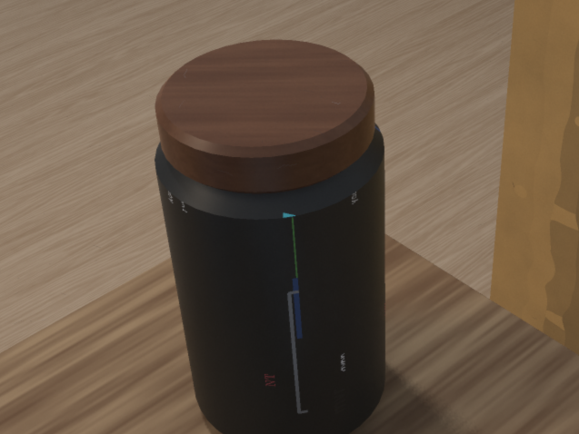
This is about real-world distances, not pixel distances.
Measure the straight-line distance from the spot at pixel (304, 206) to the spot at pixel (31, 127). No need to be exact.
206 centimeters

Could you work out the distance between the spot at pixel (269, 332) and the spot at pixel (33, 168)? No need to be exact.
189 centimeters

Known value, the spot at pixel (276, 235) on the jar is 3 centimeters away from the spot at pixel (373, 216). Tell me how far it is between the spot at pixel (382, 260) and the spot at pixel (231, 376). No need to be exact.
5 centimeters

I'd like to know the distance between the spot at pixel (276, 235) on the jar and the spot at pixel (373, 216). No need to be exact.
3 centimeters

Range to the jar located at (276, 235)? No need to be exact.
25 centimeters

